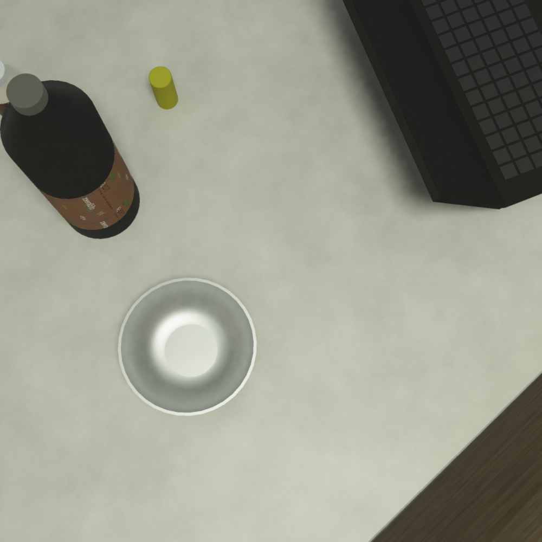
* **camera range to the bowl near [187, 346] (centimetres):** 100.7
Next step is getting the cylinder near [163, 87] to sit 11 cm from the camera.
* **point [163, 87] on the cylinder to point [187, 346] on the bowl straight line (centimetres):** 28.4
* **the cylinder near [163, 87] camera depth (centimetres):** 101
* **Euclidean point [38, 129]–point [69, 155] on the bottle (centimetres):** 4
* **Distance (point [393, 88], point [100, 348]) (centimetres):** 41.9
